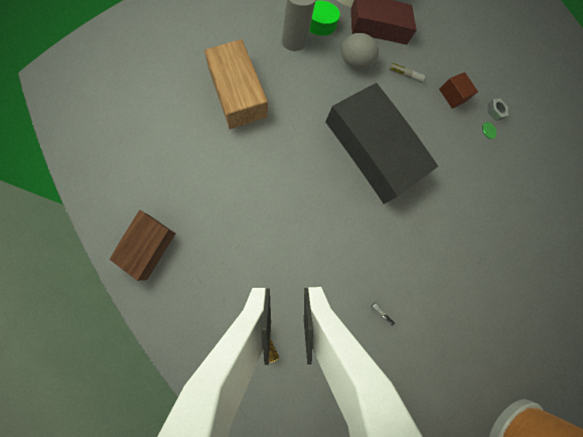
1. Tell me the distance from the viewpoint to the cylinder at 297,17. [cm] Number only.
29
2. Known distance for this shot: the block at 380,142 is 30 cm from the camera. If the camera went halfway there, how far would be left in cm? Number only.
15
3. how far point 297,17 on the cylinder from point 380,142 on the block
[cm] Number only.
15
